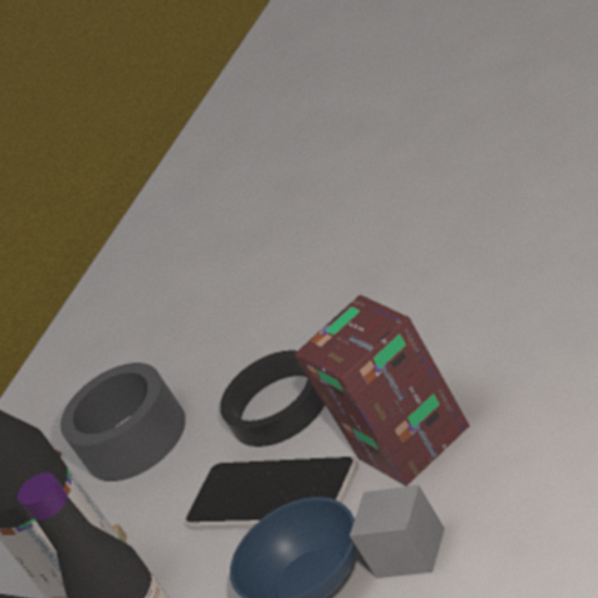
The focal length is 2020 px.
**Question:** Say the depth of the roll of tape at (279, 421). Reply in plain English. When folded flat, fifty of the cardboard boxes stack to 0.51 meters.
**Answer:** The camera is 1.72 meters from the roll of tape at (279, 421).

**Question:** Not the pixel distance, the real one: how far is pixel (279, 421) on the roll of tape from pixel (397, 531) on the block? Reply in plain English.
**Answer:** The distance is about 0.24 meters.

